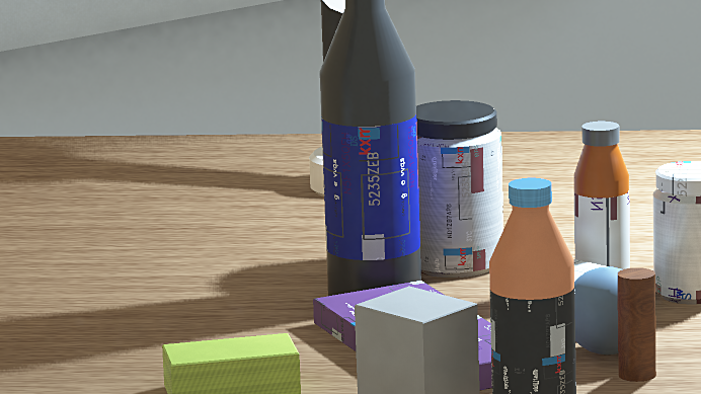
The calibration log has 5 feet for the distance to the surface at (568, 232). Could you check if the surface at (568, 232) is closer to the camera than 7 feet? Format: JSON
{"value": true}
